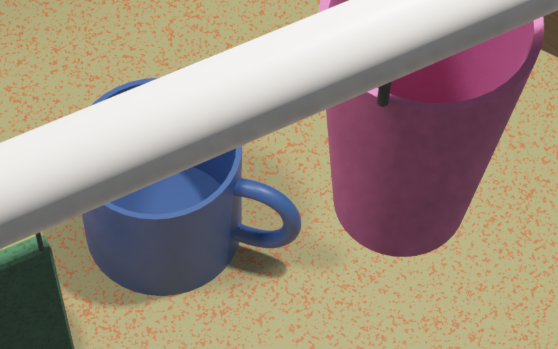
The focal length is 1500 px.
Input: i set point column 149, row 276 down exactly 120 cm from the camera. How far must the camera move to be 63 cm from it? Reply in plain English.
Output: Going by the figure you gave, it's 57 cm.
